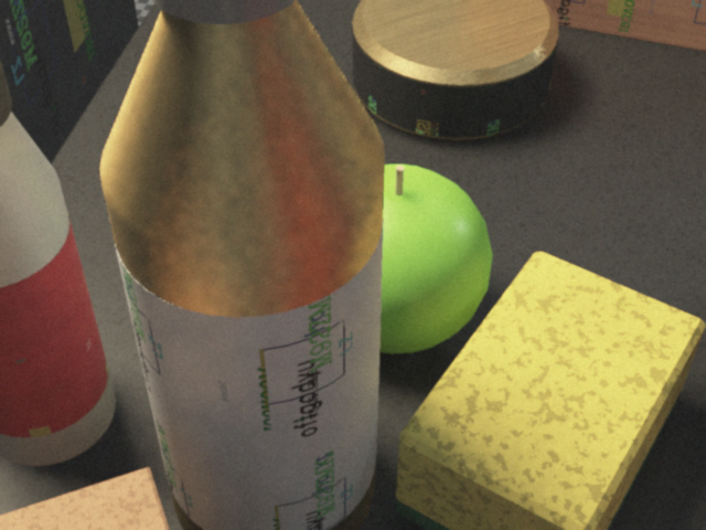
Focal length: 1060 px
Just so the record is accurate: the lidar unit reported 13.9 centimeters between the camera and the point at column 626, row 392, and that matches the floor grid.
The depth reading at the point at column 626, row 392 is 13.9 centimeters.
